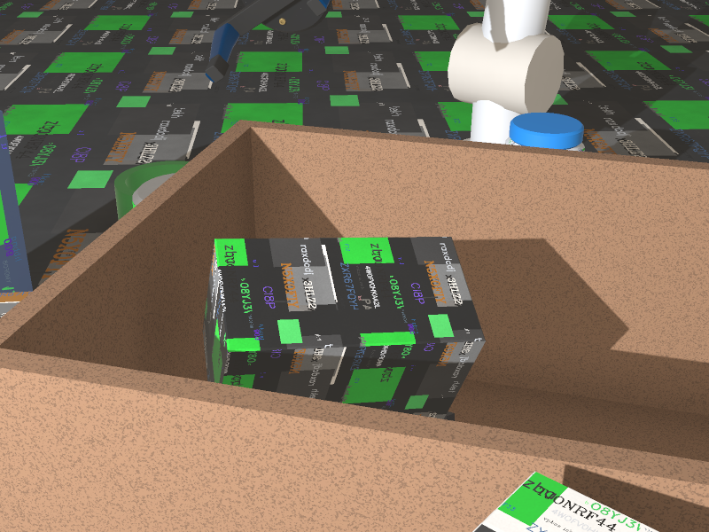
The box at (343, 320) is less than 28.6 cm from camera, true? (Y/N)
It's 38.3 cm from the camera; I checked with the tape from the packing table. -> N
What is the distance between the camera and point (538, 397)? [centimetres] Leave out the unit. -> 54.4
